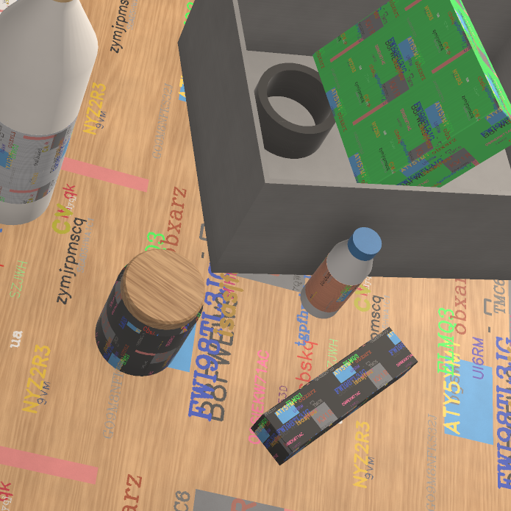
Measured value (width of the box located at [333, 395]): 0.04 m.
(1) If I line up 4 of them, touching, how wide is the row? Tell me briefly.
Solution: That comes to 0.16 m.
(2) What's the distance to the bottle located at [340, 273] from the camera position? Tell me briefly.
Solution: The camera is 0.955 m from the bottle located at [340, 273].
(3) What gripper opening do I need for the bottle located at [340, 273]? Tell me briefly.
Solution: 0.037 m wide.
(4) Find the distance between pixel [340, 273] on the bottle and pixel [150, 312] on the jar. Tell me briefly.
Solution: 0.183 m
